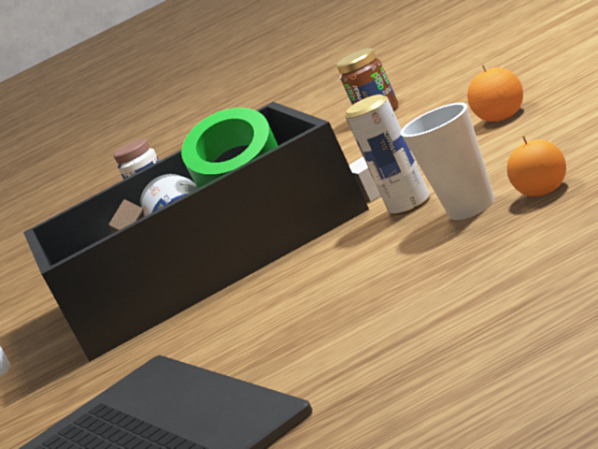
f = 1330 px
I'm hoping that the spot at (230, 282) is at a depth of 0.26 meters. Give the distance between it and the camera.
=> 1.58 meters
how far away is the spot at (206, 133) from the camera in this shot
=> 1.66 meters
